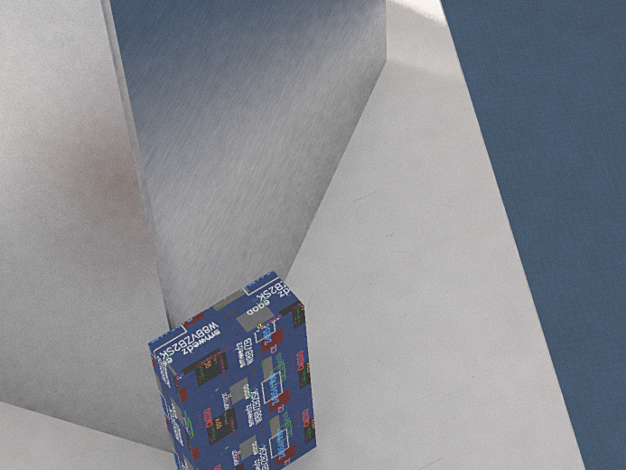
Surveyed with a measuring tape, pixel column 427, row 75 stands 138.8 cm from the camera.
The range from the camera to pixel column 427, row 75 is 138.8 cm.
